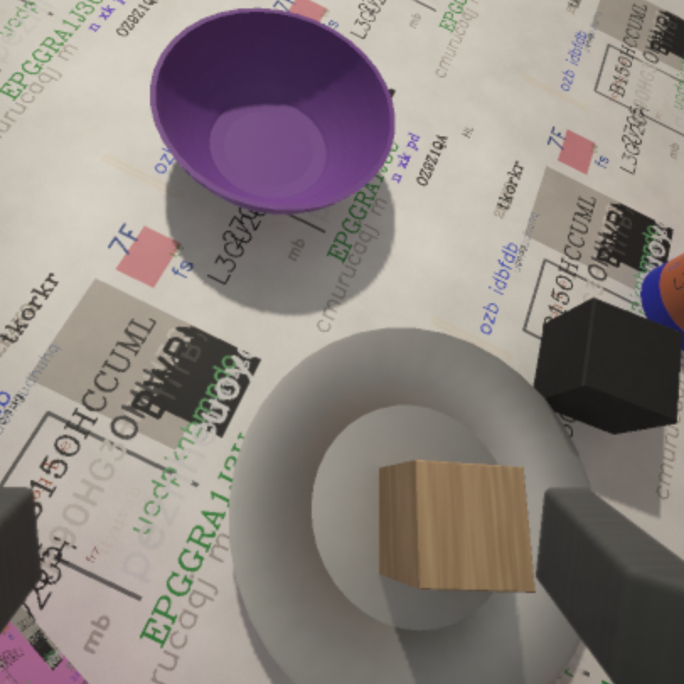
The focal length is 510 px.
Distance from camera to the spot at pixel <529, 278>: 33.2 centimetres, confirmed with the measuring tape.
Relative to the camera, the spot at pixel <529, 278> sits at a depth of 33.2 centimetres.
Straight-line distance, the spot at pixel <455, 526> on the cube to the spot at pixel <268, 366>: 11.9 centimetres.
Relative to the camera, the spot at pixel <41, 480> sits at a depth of 22.7 centimetres.
